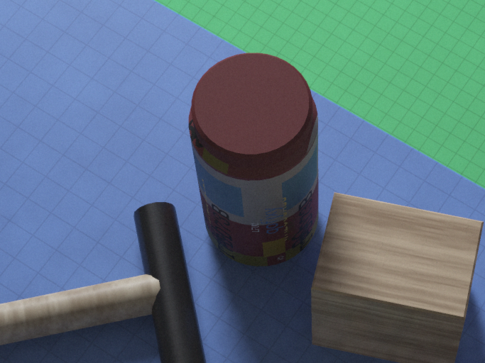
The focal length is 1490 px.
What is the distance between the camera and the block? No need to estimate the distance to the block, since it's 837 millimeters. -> Relative to the camera, the block sits at a depth of 837 millimeters.
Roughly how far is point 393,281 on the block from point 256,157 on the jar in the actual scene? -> Going straight from point 393,281 on the block to point 256,157 on the jar covers 106 millimeters.
